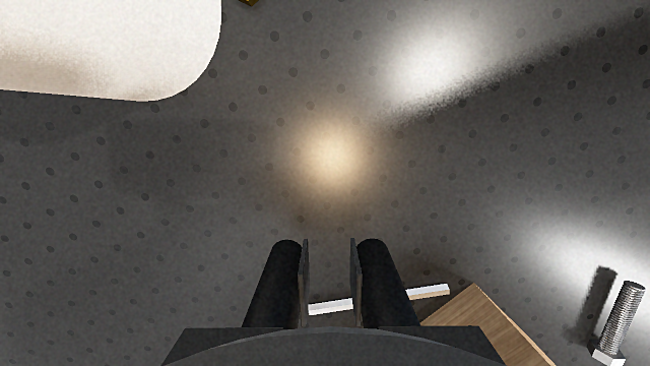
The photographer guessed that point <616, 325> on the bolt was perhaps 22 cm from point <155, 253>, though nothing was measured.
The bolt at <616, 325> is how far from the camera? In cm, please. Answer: Approximately 13.3 centimetres.
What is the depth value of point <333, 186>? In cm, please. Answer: Estimated at 11.5 centimetres.
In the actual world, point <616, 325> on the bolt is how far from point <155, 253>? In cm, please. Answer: That's roughly 26.1 centimetres.
